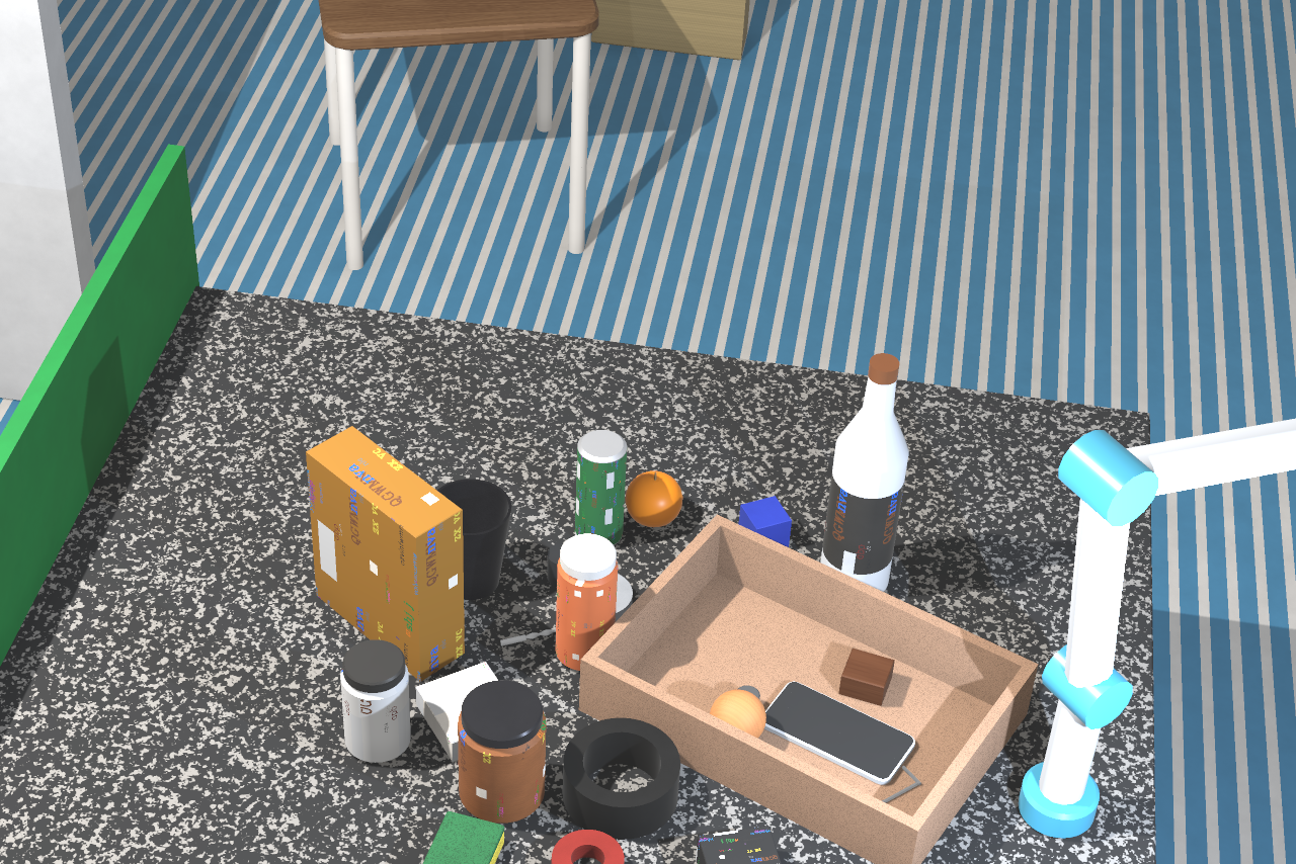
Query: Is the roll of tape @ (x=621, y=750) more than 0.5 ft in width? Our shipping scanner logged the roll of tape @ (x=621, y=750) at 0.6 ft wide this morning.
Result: Yep.
